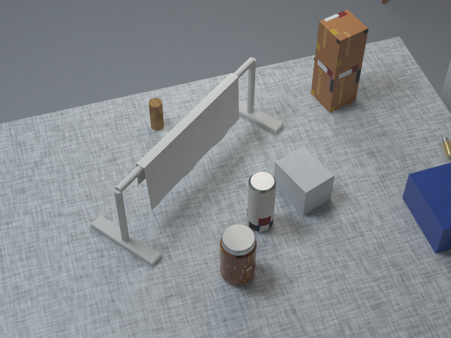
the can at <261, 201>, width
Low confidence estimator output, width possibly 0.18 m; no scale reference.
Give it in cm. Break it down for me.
Depth ≈ 160.1 cm
Endpoints: (247, 200), (274, 202)
Span in the image = √((274 − 247)² + (202 − 200)²) = 27 px
Focal length ≈ 830 px
Actual span = depth × span in the image ÷ focal length = 160.1 × 27 ÷ 830 = 5.2 cm
